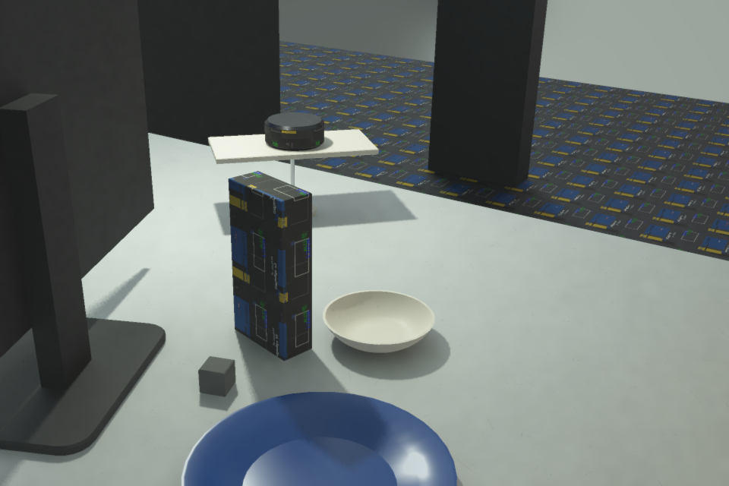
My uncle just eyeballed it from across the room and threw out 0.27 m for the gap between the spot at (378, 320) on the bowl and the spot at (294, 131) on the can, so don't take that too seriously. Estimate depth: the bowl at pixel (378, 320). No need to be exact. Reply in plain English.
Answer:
0.93 m or so.
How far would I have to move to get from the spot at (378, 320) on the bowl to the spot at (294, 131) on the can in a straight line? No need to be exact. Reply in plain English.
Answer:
Around 0.34 m.
